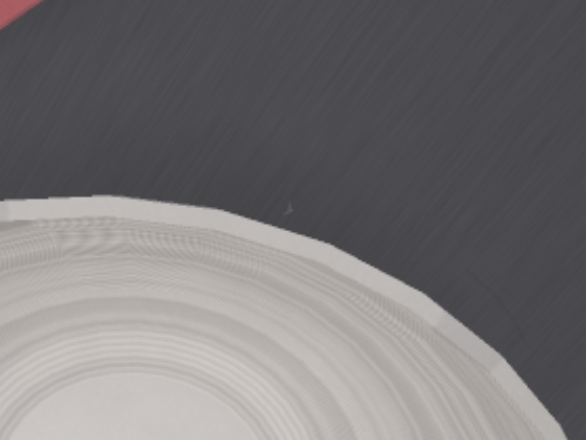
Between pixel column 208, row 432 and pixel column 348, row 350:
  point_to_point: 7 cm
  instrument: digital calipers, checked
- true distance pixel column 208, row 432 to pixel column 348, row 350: 7 cm
